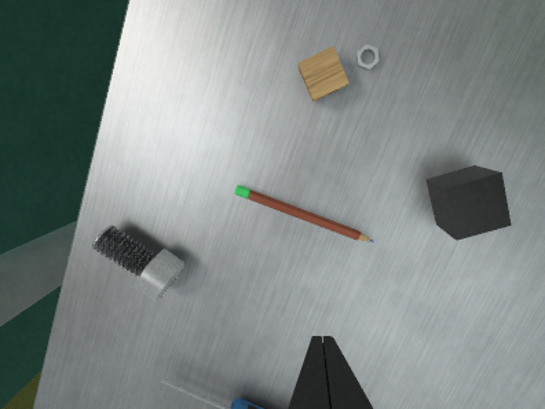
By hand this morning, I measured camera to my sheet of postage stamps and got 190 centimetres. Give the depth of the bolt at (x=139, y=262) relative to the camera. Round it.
24 centimetres.
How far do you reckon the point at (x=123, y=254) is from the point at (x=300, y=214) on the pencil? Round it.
12 centimetres.
